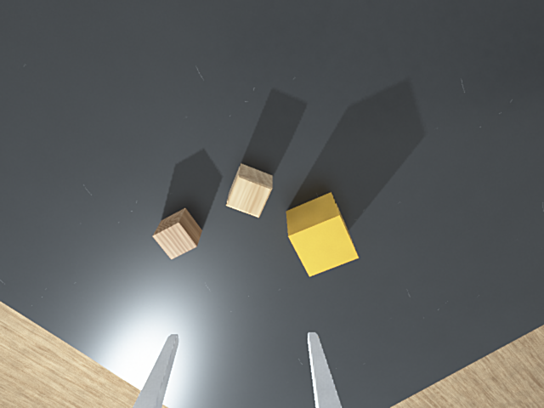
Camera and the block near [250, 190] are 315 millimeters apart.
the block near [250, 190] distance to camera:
315 millimeters.
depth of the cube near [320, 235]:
316 millimeters.
